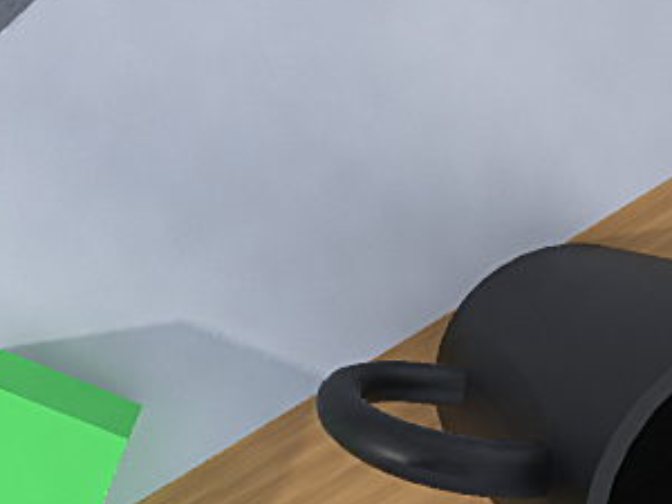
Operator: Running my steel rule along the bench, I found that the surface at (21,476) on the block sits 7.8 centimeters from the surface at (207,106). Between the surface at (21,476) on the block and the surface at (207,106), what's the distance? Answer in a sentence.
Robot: I get 7.8 centimeters.
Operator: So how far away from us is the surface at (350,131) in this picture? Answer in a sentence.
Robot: The camera is 16.1 centimeters from the surface at (350,131).
